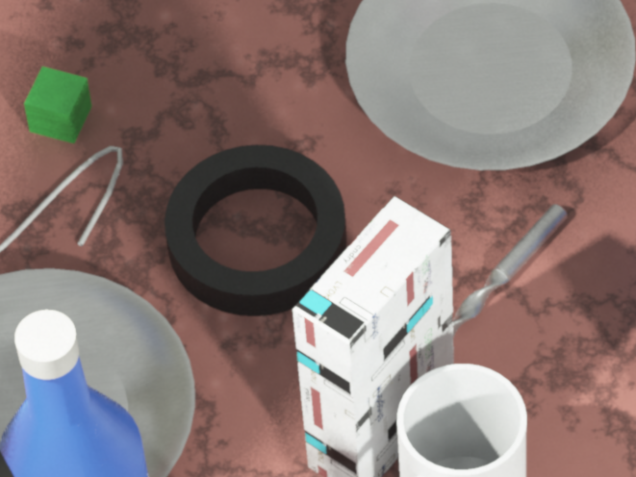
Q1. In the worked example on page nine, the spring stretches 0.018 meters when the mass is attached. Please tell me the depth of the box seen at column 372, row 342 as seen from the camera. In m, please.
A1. 1.85

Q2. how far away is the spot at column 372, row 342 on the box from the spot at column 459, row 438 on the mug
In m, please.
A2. 0.13

